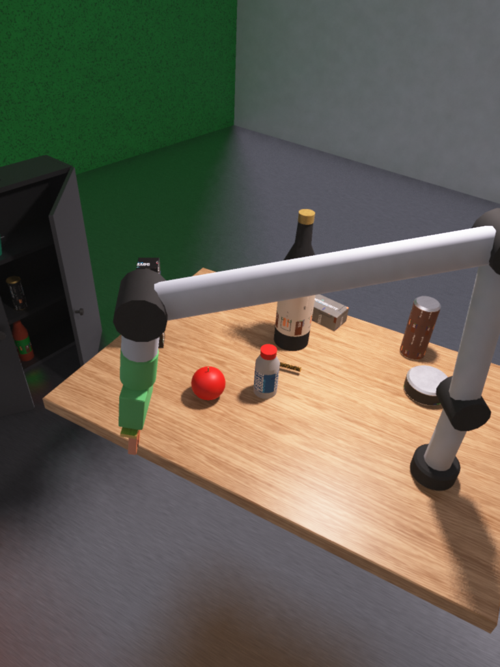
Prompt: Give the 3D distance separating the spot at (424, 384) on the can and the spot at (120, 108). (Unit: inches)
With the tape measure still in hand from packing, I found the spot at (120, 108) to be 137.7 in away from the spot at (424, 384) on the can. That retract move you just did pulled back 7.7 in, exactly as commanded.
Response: 137.7 in.

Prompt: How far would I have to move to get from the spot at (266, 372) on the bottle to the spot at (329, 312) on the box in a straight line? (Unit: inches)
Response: About 10.2 in.

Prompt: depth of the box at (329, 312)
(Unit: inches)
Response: About 42 in.

